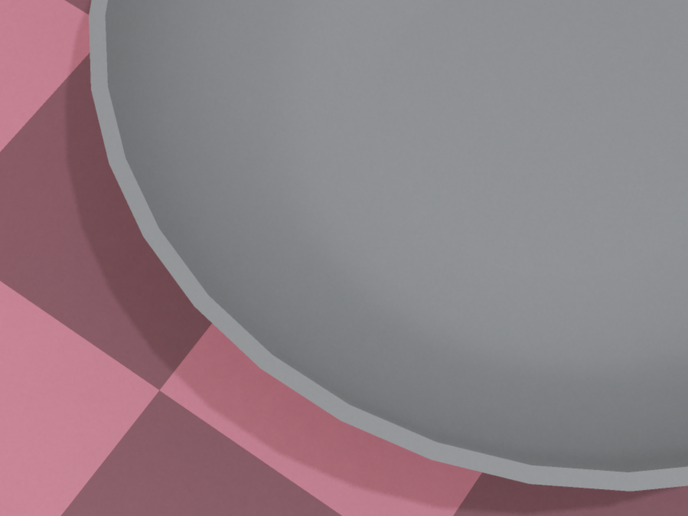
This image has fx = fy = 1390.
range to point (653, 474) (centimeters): 21.7
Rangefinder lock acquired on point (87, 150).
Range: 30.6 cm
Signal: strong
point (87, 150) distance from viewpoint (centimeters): 30.6
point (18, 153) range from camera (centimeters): 30.6
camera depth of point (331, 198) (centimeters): 29.5
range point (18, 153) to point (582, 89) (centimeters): 12.5
